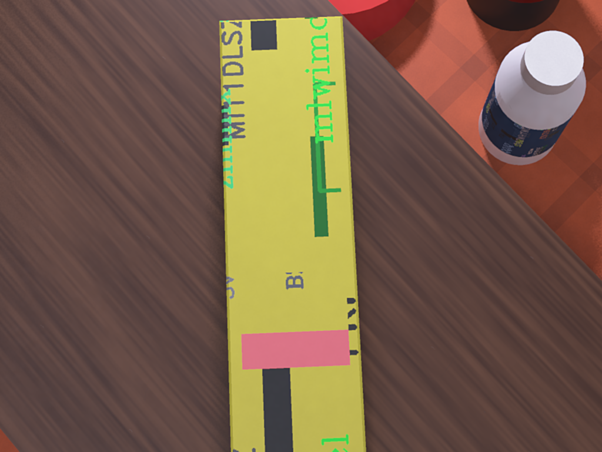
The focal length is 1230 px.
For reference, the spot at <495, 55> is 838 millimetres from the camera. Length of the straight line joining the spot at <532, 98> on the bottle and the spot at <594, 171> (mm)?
around 116 millimetres
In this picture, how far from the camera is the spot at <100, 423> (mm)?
around 495 millimetres
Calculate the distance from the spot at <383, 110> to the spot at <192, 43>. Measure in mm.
around 88 millimetres
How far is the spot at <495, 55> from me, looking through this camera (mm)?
838 millimetres
